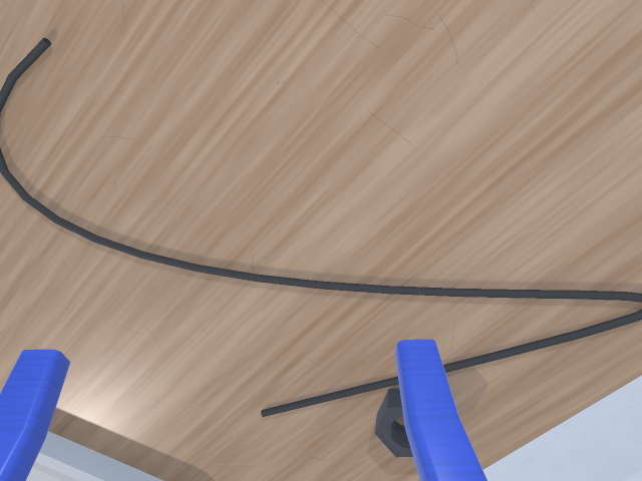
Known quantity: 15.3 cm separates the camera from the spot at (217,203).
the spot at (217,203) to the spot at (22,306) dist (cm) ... 9.2
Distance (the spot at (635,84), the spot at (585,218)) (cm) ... 3.6
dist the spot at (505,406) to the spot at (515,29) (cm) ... 11.4
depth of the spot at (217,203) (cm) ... 15.3
